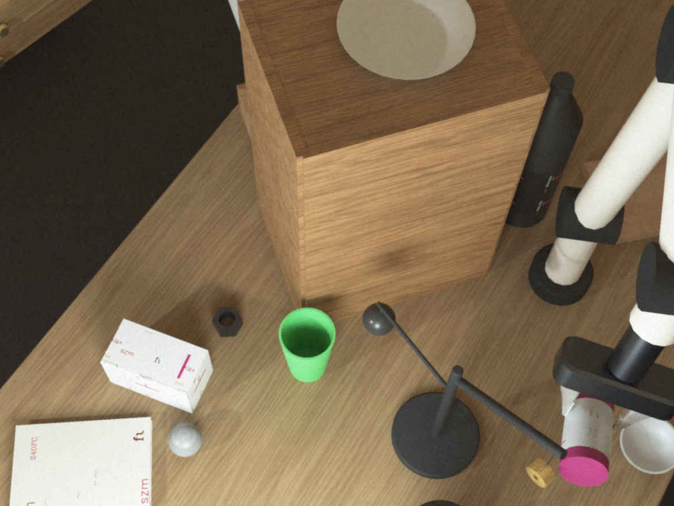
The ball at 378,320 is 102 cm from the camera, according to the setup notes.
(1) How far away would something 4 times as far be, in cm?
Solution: 408 centimeters
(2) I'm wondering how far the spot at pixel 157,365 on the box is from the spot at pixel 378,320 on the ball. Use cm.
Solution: around 25.9 centimeters
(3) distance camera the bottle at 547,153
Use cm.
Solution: around 111.4 centimeters
